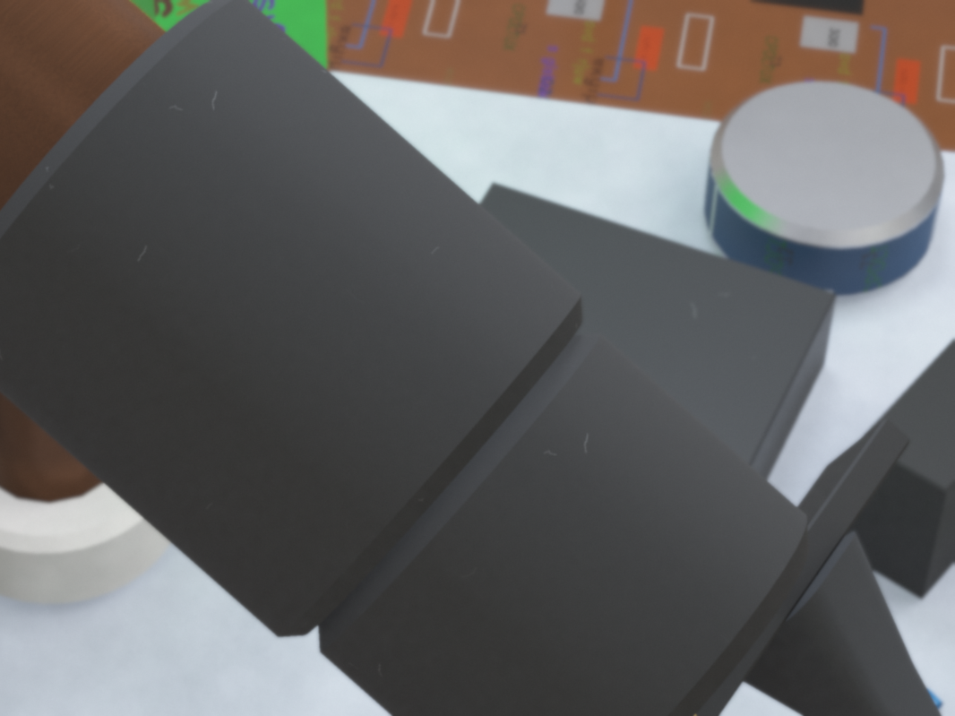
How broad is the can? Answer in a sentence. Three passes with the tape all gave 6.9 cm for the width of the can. The answer is 6.9 cm.
